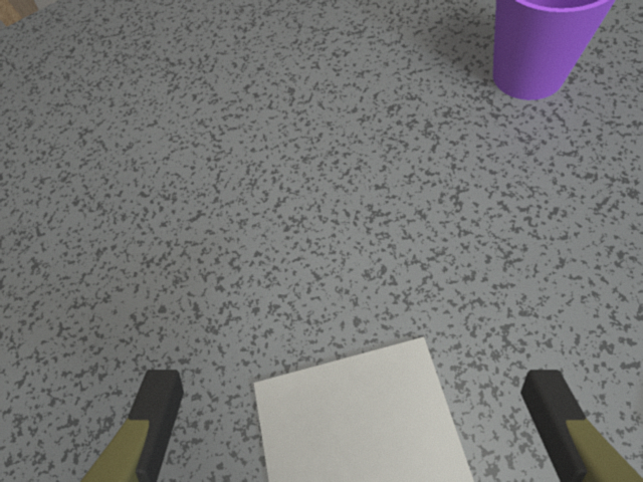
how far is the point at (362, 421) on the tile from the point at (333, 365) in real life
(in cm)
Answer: ~3.3 centimetres.
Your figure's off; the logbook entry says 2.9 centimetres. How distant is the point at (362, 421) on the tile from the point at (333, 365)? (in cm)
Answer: 2.9 centimetres.
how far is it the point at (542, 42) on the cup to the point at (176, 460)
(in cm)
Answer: ~27.7 centimetres.
